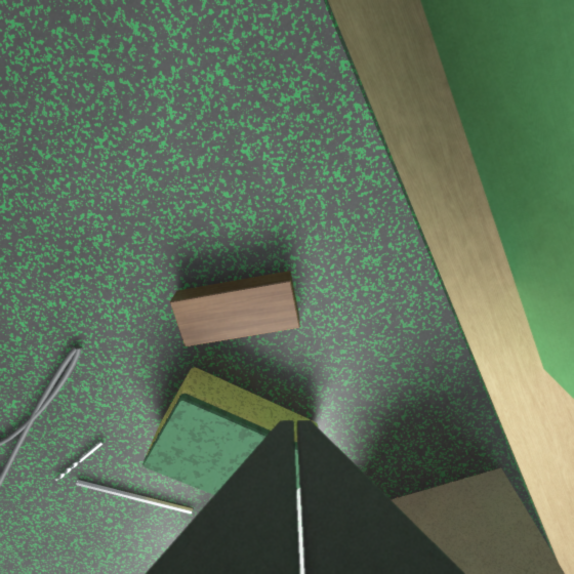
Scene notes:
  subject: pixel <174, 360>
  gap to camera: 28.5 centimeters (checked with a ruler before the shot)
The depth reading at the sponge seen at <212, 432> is 26.3 centimeters.
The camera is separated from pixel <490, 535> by 28.4 centimeters.
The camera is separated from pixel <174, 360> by 28.5 centimeters.
